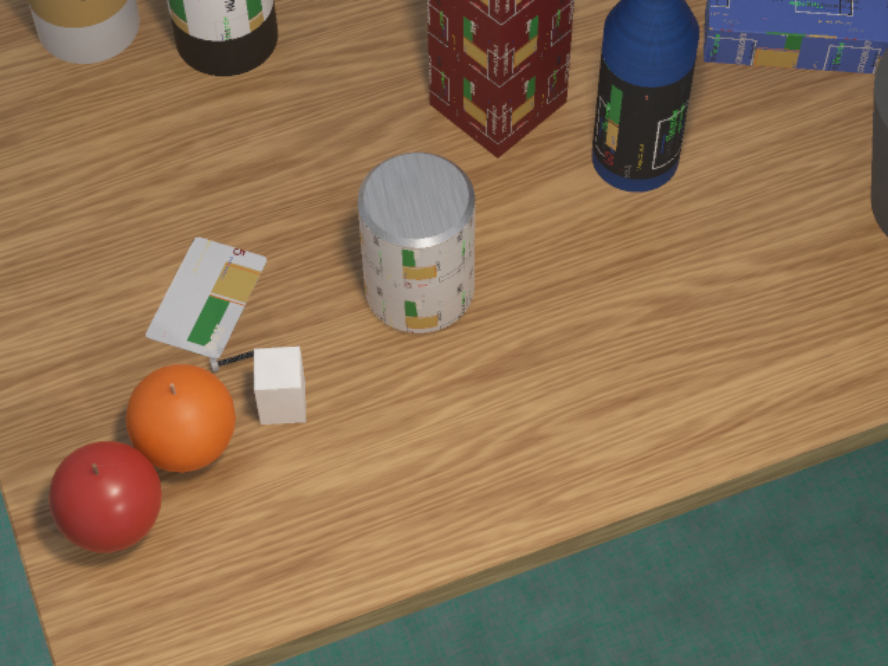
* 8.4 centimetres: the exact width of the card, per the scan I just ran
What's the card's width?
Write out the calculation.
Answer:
Physical size ≈ 8.4 cm (from the question)
No estimate is needed, so the answer is 8.4 cm.
